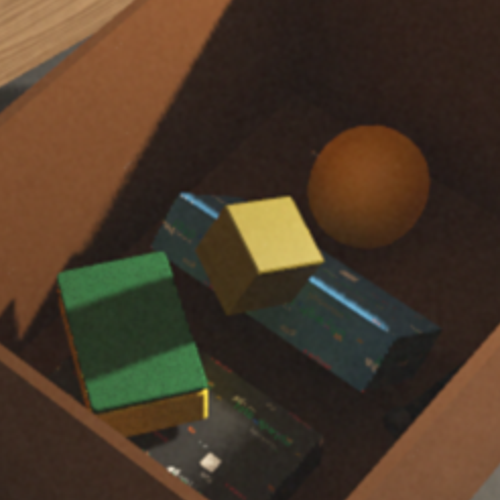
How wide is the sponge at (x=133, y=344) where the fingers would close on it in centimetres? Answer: roughly 7.2 cm
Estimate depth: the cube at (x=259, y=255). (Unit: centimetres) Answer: roughly 89.4 cm
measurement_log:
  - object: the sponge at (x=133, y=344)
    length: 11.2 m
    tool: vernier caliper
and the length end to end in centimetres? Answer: It looks closer to 11.2 cm, so I'd double-check that 11.2 m.
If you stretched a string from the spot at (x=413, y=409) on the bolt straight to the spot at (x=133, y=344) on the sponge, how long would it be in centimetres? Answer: roughly 19 cm
